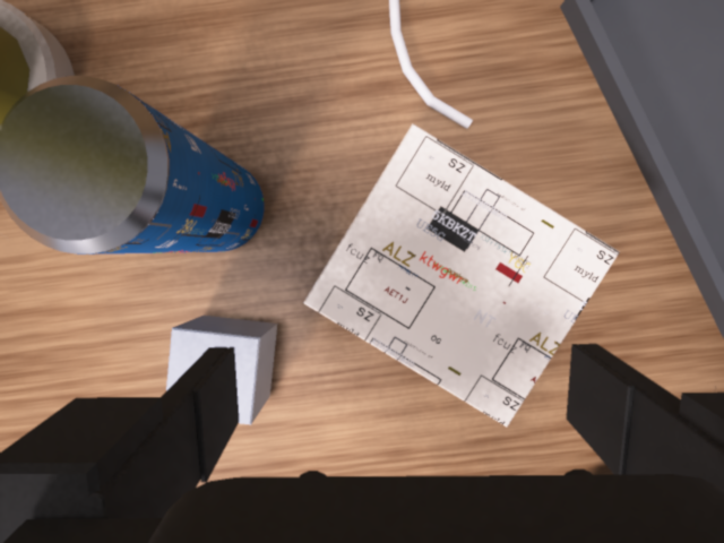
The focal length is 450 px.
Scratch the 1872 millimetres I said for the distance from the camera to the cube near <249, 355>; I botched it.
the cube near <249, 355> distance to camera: 223 millimetres
